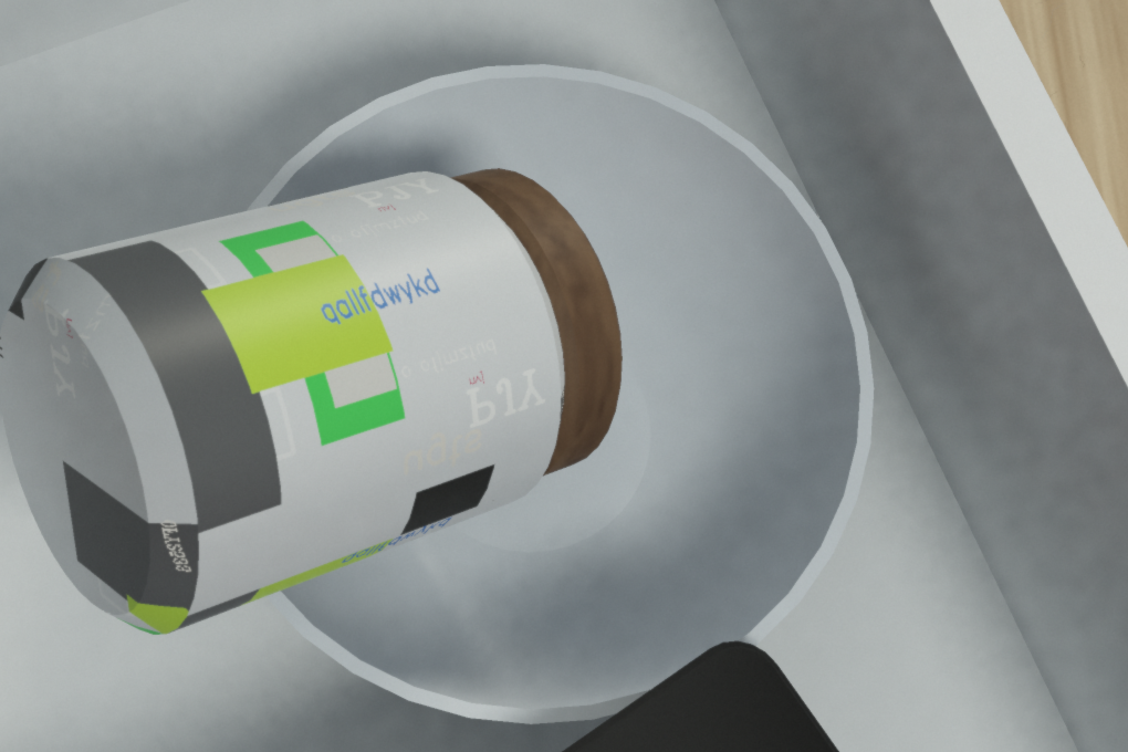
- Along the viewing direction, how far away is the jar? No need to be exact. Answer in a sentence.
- That's 0.32 metres.
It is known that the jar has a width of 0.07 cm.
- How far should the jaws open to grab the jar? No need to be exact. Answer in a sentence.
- That 0.07 cm doesn't fit this picture. I'd estimate 0.07 metres.
